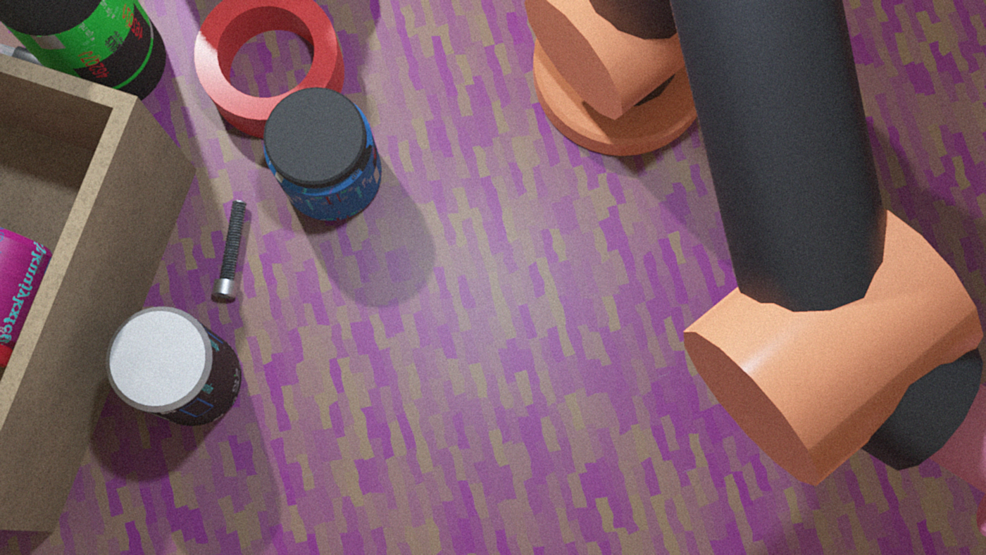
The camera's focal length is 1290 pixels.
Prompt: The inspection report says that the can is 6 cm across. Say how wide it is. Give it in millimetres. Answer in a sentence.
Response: The true width of the can is 60 millimetres.

